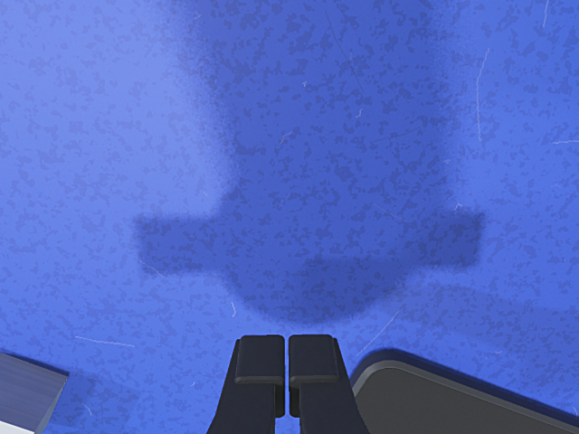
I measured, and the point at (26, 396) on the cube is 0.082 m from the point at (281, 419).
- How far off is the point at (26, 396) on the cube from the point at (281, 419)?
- 0.082 m
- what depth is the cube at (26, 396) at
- about 0.137 m
